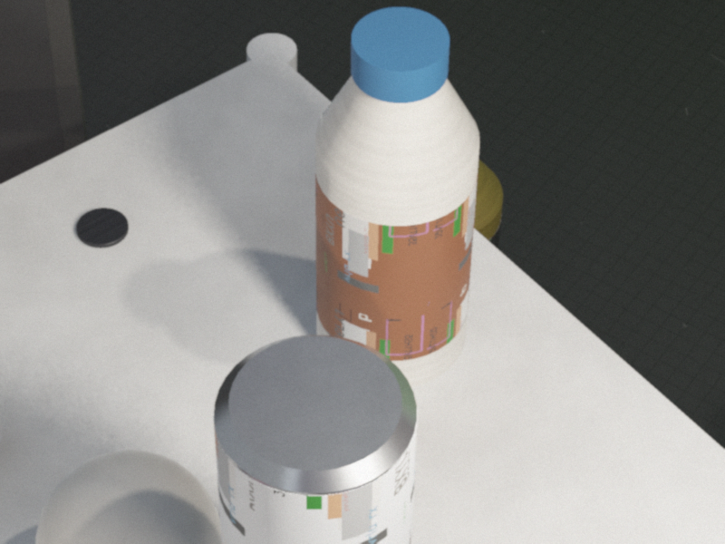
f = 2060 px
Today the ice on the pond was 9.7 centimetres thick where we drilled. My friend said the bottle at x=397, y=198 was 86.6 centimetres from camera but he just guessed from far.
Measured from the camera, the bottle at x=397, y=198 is 64.2 centimetres away.
